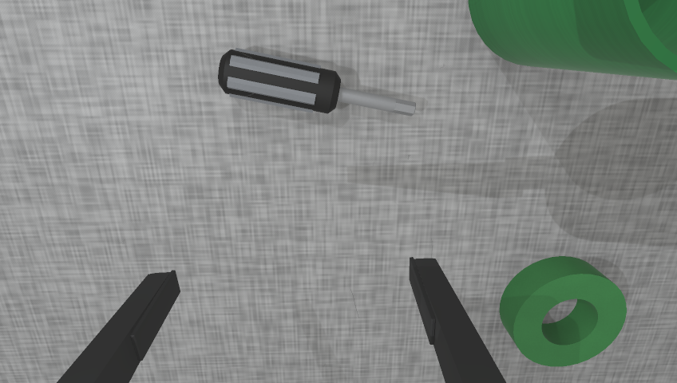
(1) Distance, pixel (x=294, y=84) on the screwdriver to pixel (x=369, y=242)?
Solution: 0.098 m
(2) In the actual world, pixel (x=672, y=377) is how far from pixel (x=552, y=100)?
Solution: 0.22 m
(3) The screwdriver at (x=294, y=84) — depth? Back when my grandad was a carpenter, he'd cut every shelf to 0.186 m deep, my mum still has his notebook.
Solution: 0.17 m
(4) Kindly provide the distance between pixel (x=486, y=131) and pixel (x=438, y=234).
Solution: 0.062 m
